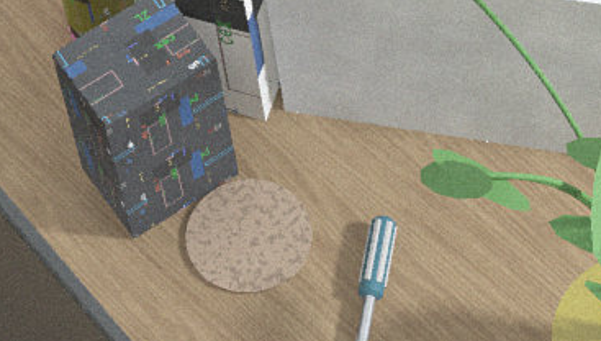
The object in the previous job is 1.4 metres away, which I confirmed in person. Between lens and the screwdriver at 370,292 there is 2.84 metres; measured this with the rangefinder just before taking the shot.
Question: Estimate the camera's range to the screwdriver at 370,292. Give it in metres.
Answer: 2.84 metres.

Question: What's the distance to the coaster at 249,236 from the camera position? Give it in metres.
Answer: 2.88 metres.

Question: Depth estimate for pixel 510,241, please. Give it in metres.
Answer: 2.87 metres.

